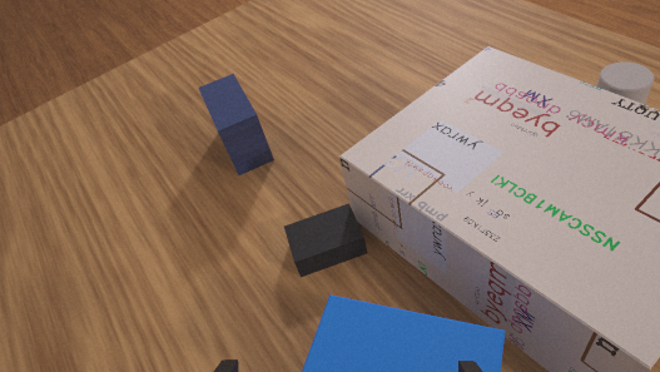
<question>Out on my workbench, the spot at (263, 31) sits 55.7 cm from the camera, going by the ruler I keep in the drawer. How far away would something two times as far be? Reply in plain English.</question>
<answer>It works out to 111.4 cm.</answer>
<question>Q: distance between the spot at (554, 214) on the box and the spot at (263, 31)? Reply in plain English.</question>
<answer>Straight line: 41.3 cm.</answer>
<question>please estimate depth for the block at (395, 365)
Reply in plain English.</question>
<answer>It's 20.7 cm away.</answer>
